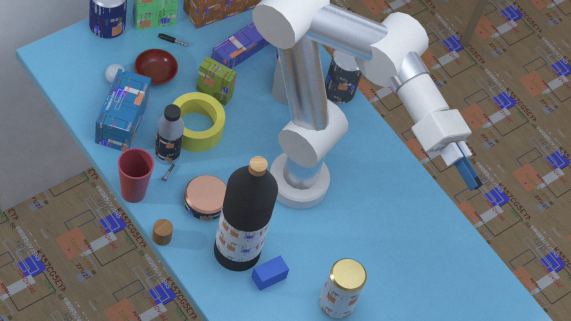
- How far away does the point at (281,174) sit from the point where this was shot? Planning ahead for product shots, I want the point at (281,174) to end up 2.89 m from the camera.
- roughly 2.35 m
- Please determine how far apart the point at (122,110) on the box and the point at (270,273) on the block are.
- roughly 0.42 m
